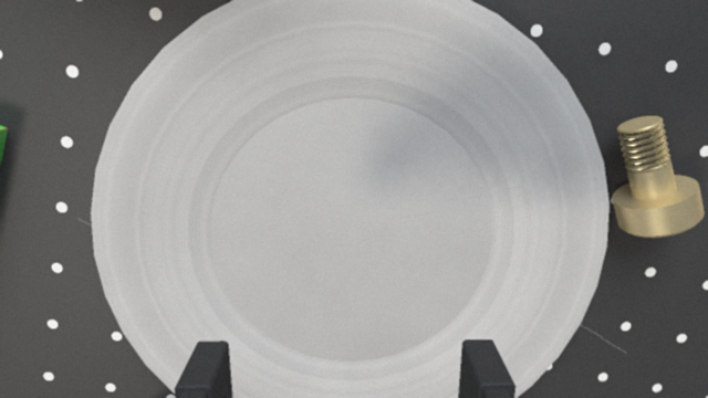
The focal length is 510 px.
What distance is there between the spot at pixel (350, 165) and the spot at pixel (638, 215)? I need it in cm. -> 14.3 centimeters
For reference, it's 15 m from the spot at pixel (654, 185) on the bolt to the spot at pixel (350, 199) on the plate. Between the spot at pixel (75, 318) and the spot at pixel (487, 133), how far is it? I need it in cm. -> 25 centimeters
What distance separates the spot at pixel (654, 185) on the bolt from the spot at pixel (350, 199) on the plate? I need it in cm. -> That 15 m doesn't fit this picture. I'd estimate 14.9 centimeters.
